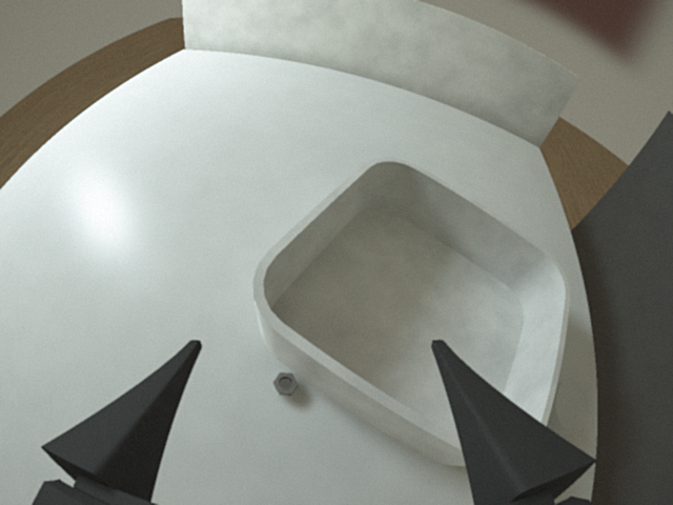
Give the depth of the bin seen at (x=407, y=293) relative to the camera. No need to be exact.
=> Roughly 27 cm
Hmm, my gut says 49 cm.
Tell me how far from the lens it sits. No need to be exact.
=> Roughly 27 cm
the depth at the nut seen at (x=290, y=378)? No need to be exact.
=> Roughly 21 cm
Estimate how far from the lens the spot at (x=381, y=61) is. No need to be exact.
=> Roughly 53 cm
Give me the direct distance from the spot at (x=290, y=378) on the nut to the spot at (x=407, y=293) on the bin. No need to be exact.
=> Roughly 13 cm
